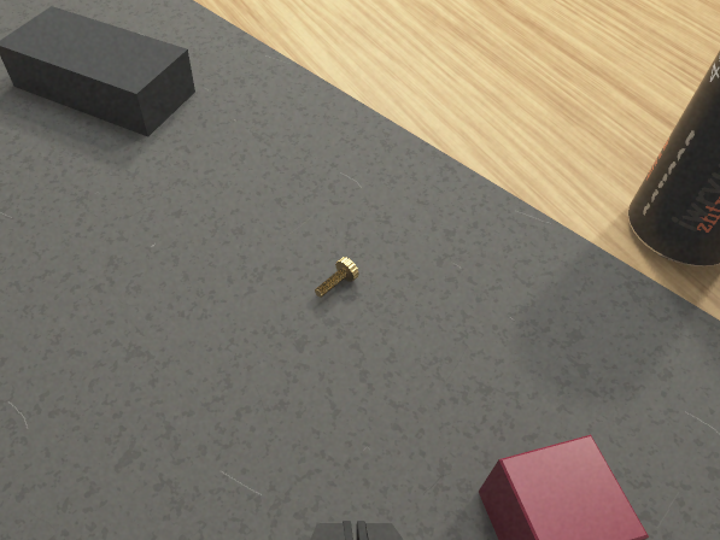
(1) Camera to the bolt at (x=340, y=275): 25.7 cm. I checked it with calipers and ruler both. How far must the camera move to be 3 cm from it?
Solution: 22.7 cm.
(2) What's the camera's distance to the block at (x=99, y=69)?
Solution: 30.4 cm.
